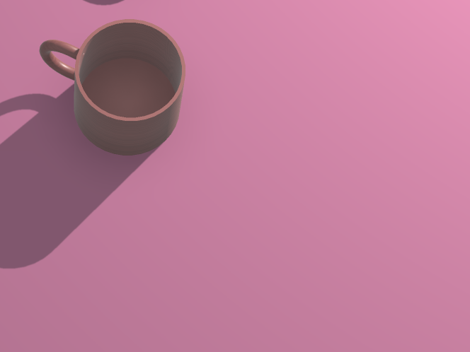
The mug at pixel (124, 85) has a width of 0.1 m.
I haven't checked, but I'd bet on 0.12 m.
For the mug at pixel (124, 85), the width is 0.1 m.
